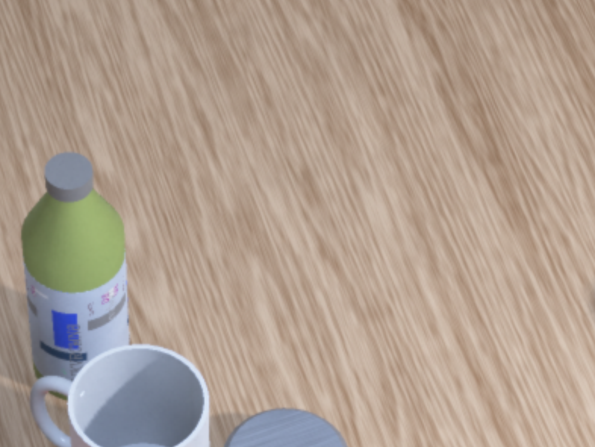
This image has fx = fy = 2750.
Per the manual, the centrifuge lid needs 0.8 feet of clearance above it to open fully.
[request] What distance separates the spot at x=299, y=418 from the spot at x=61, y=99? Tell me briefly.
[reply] Somewhere around 1.2 feet.
